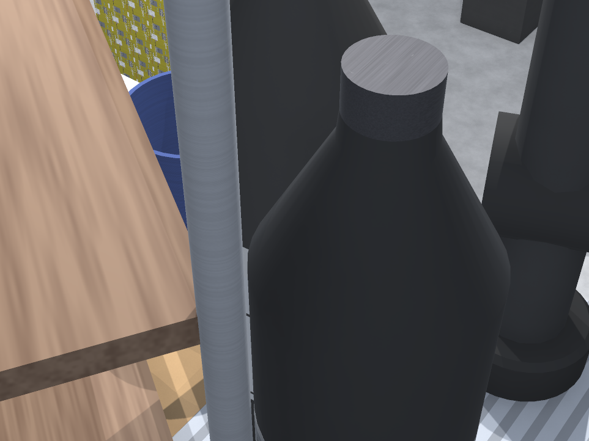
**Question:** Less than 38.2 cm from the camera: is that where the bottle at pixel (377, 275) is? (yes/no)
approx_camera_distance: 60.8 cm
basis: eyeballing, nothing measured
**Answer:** Yes.

